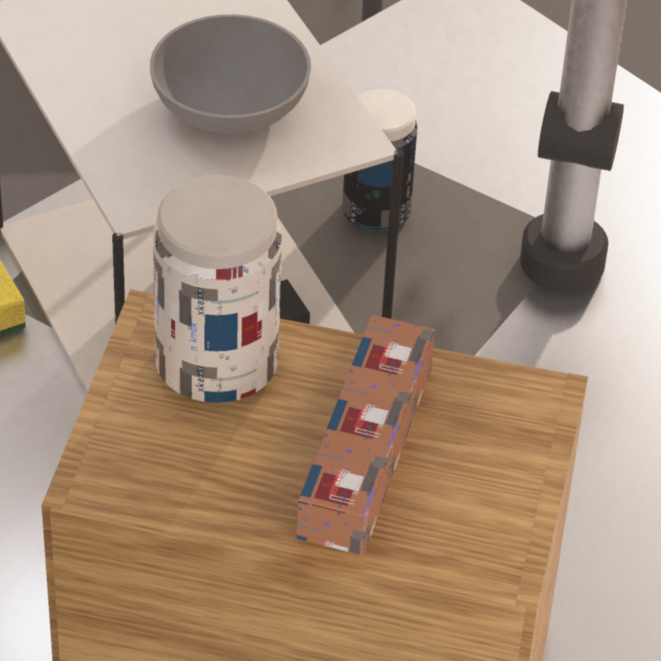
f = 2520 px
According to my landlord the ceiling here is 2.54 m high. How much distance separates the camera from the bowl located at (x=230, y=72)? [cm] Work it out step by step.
Actual size ≈ 12.5 cm
Opposite edges: (150, 74), (309, 74)
Apparent size = 309 - 150 = 159 px
Depth = focal length × actual size / apparent size = 2520 × 12.5 / 159 = 198.1 cm
